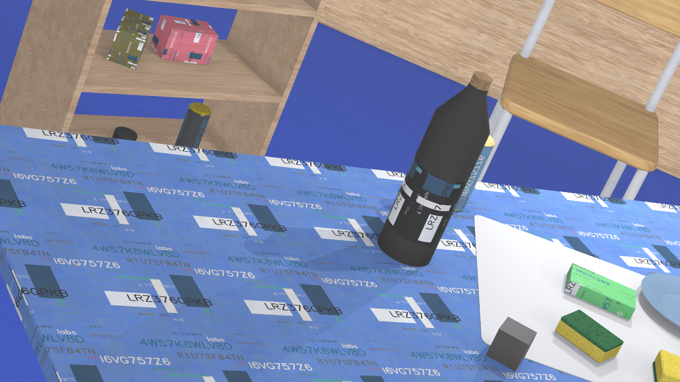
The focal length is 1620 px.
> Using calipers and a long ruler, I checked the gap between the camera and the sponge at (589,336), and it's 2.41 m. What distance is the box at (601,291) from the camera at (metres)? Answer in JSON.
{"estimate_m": 2.57}
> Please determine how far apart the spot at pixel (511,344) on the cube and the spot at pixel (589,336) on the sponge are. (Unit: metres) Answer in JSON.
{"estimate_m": 0.18}
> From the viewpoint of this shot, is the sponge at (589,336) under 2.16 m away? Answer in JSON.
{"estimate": false}
